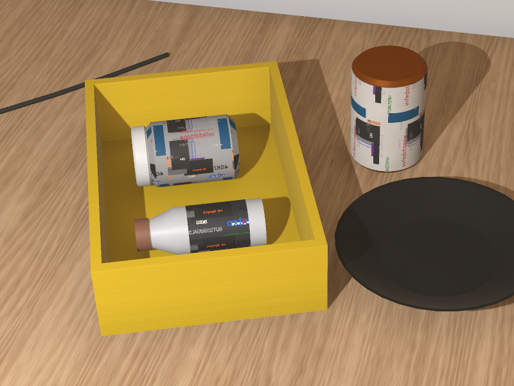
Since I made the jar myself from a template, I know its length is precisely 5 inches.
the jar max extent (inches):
5
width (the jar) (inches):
3.1
